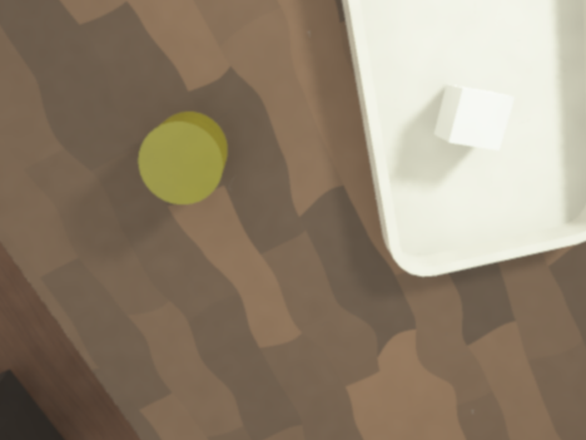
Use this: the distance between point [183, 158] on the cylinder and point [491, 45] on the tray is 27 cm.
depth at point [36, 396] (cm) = 182
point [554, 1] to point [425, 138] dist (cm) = 15
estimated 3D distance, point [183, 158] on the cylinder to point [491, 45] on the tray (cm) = 27
